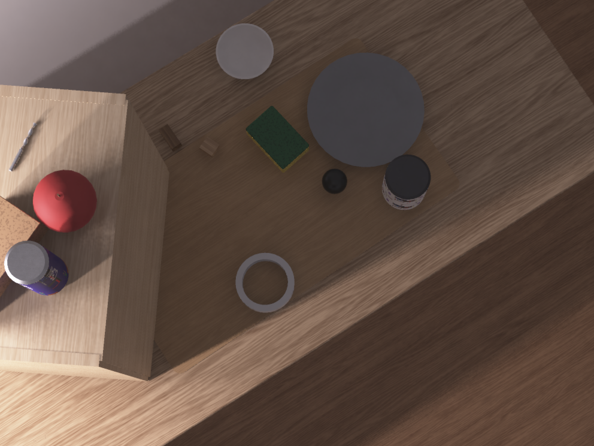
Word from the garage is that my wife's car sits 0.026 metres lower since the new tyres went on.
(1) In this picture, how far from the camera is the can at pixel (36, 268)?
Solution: 1.58 metres
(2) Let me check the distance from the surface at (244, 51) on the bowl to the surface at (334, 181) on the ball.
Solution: 0.28 metres
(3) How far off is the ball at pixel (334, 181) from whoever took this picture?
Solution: 2.18 metres
